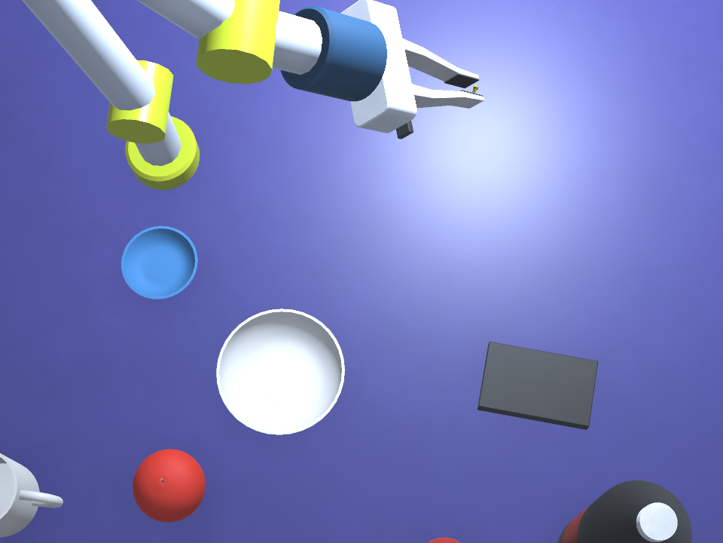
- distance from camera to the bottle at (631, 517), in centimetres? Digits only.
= 103.7
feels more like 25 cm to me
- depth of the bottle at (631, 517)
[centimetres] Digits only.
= 103.7
